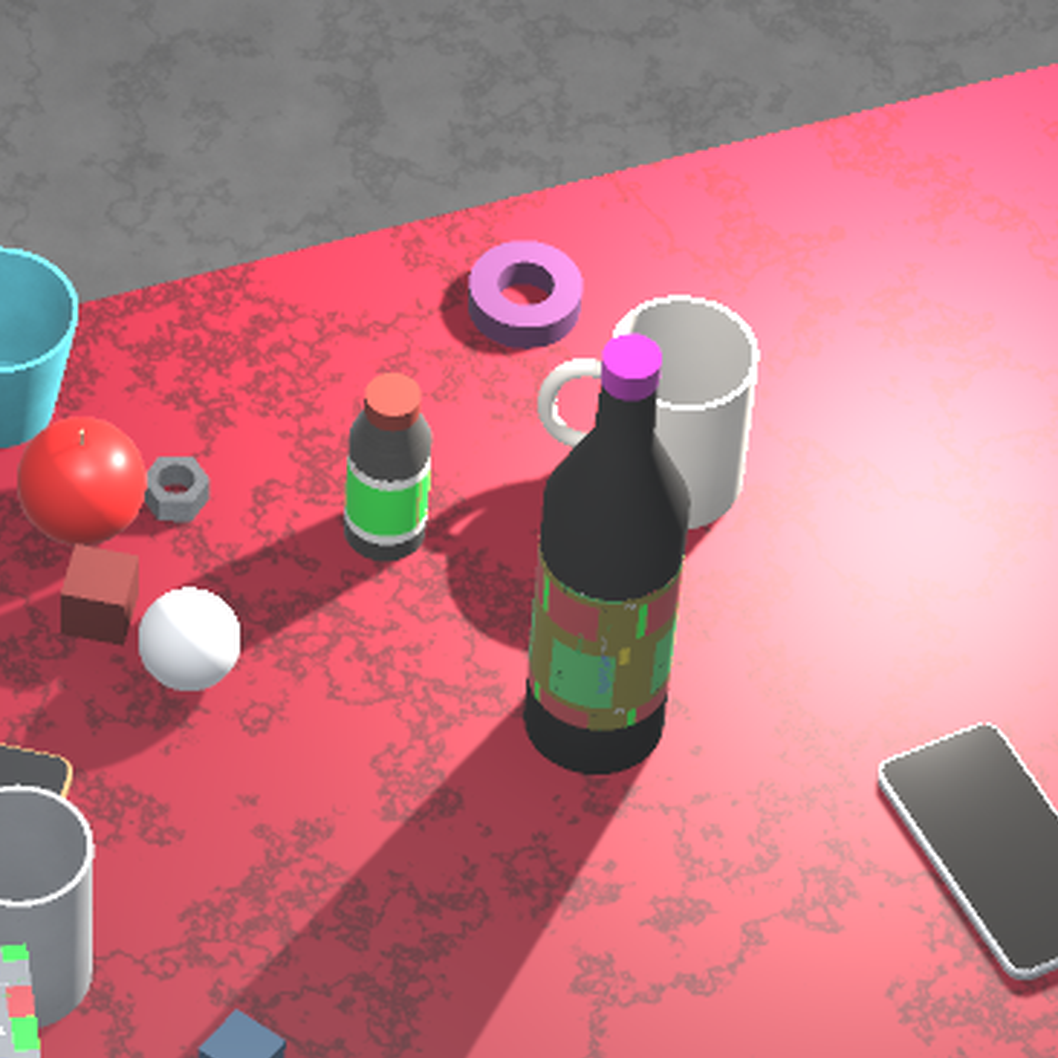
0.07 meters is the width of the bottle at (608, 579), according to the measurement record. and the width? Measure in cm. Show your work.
Actual size = 7.0 cm (your figure)
No estimate is needed, so the answer is 7.0 cm.
